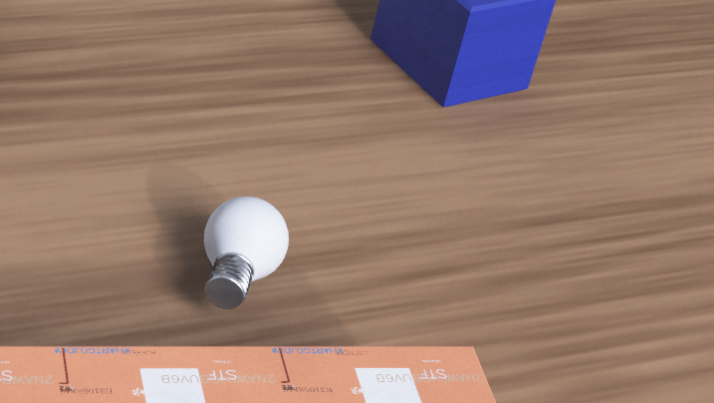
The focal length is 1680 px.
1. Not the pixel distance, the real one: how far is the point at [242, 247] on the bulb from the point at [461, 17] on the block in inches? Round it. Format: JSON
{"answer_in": 5}
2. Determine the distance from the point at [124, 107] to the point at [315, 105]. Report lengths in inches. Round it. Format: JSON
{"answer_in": 3}
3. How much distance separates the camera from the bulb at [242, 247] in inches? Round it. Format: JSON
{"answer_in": 19}
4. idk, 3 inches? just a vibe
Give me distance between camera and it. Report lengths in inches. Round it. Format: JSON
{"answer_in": 19}
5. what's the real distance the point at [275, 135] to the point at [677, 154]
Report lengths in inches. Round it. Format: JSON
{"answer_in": 6}
